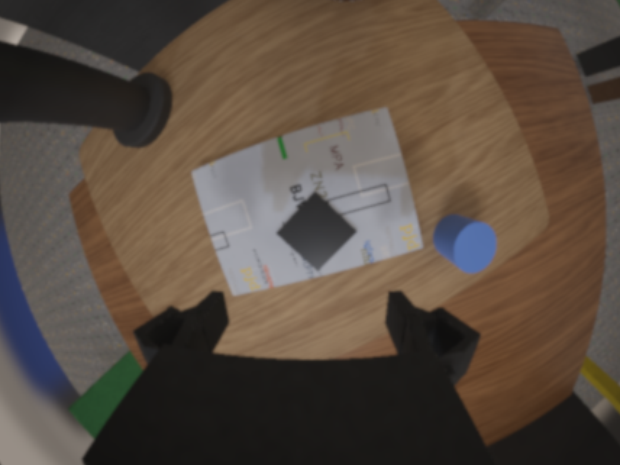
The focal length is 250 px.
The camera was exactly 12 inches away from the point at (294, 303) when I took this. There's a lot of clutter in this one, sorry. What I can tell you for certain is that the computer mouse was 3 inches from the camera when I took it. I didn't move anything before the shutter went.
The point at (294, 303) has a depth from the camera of 12 inches.
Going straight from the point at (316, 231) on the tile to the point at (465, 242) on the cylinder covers 6 inches.
